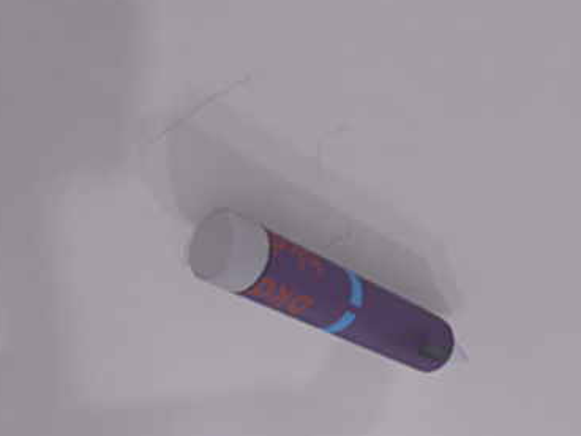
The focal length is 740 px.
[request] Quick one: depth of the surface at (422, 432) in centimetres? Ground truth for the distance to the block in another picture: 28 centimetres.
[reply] ~25.7 centimetres.
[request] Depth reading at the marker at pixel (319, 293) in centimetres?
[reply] ~16.3 centimetres.
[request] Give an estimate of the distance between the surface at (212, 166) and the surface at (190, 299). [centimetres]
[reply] ~4 centimetres.
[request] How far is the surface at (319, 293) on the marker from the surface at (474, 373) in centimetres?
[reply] ~9.7 centimetres.
